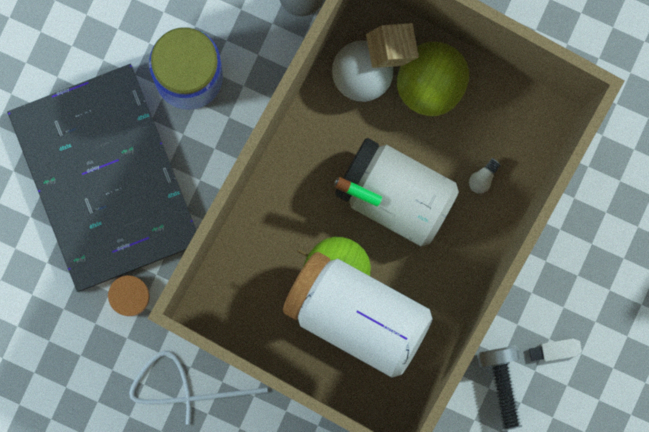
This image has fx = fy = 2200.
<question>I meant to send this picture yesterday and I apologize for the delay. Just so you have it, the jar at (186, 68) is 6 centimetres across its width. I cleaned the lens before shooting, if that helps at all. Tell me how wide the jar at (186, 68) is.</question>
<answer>6 centimetres</answer>
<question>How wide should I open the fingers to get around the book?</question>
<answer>around 12 centimetres</answer>
